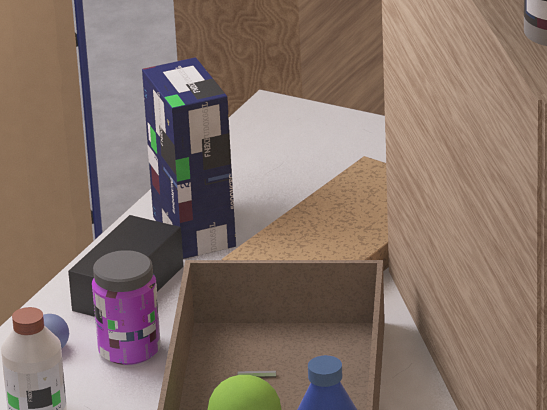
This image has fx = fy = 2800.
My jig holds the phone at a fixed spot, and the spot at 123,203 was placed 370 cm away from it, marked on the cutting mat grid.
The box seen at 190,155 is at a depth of 237 cm.
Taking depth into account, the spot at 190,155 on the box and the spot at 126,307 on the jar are 18 cm apart.
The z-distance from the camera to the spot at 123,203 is 370 cm.
